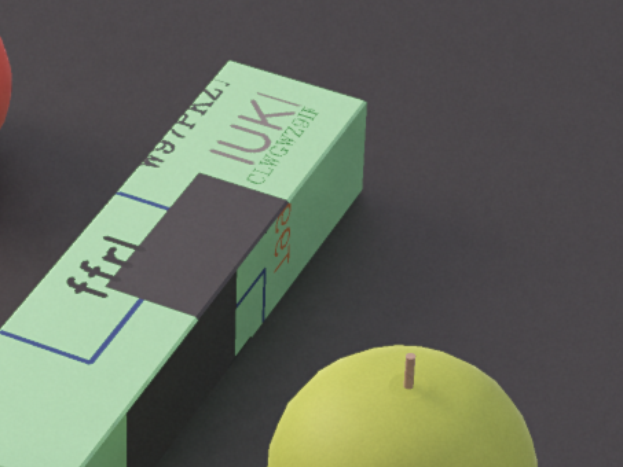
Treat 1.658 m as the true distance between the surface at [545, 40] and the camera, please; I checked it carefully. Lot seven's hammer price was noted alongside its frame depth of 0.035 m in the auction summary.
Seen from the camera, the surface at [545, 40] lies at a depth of 1.658 m.
